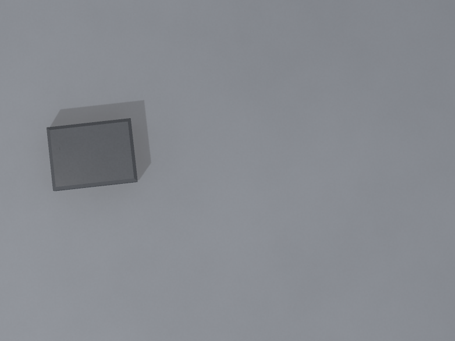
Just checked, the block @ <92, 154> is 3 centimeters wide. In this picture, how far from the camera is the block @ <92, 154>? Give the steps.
True span ≈ 3.0 cm, as given
Endpoints: (50, 159), (134, 150)
Span in the image = √((134 - 50)² + (159 - 150)²) = 84 px
Focal length ≈ 1240 px
Distance = focal length · true span / span in the image = 1240 · 3.0 / 84 = 44.3 cm
